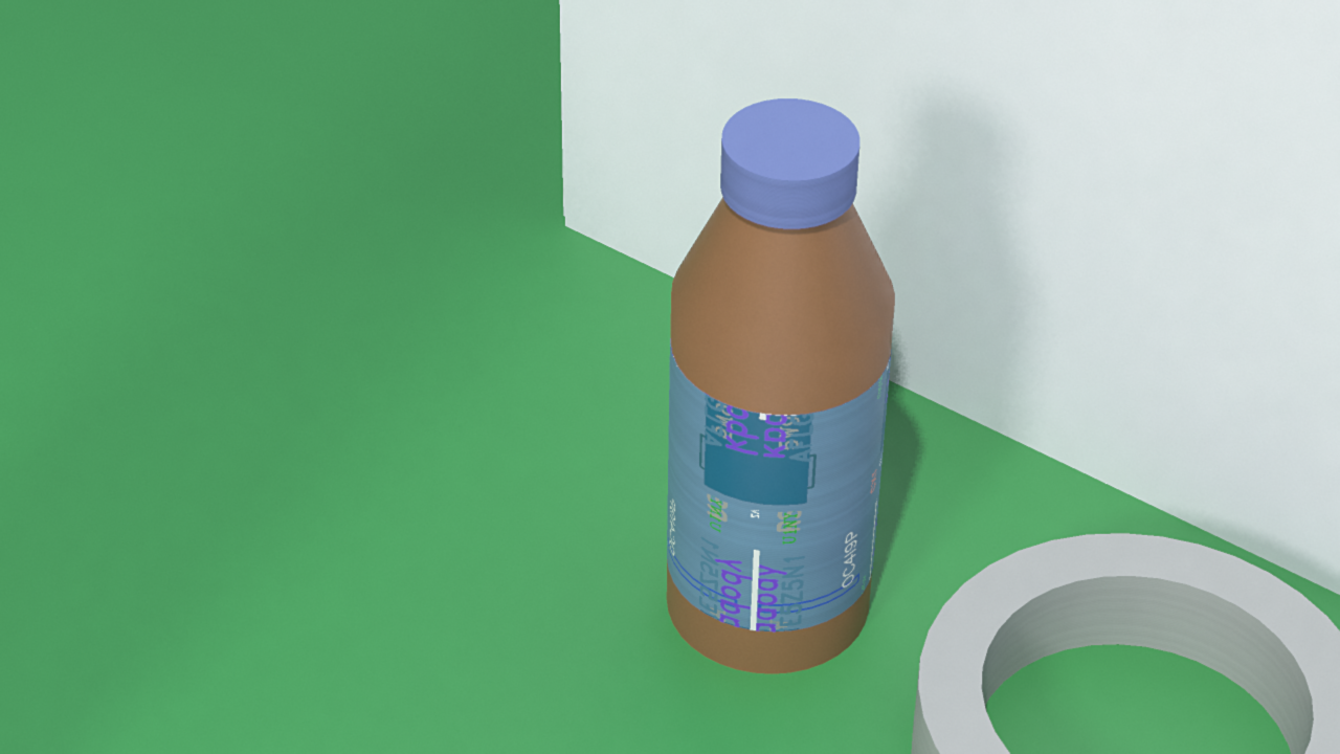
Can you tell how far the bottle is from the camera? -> 60.6cm
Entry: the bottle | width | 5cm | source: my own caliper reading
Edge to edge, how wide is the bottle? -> 5cm
